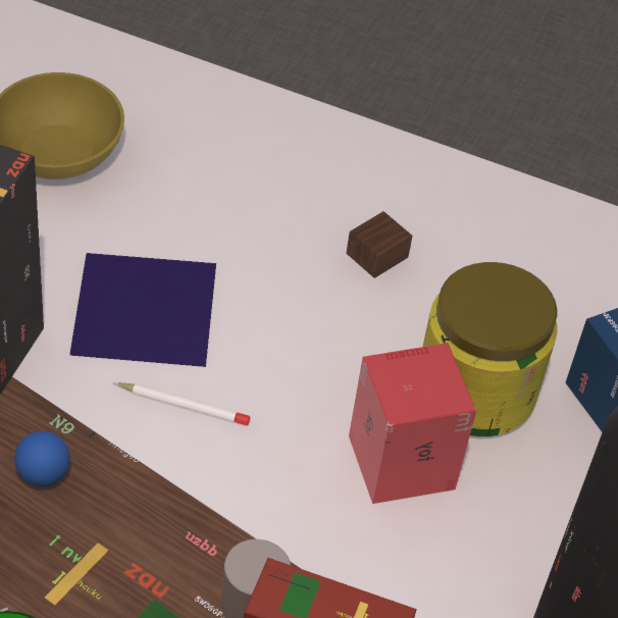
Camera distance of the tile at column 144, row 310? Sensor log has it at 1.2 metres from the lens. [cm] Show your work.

Distance from the camera ≈ 120.0 cm (given)
No estimate is needed, so the answer is 120.0 cm.
